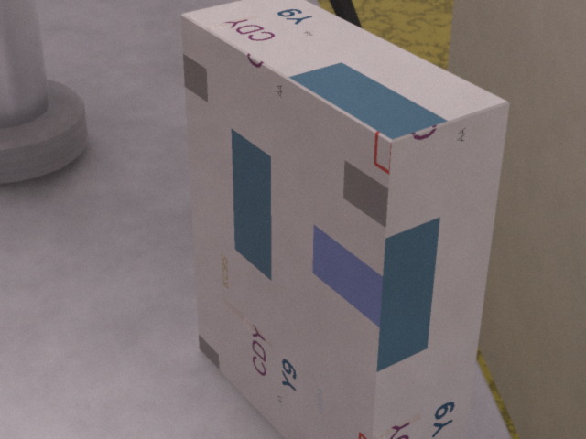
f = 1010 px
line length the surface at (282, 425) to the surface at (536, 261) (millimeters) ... 861
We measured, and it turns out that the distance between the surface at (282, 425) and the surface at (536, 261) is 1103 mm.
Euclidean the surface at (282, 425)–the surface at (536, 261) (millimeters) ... 1103
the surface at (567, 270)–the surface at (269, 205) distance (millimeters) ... 1063
